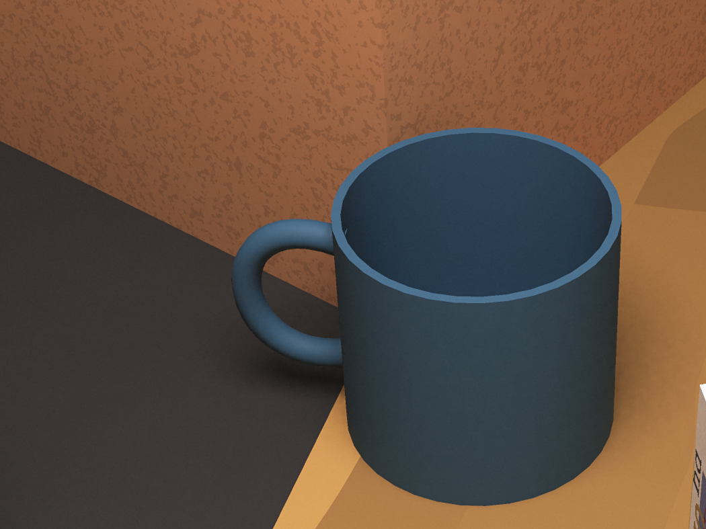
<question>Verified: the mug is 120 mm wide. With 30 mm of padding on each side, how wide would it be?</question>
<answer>It works out to 180 mm.</answer>
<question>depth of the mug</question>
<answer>The camera is 543 mm from the mug.</answer>
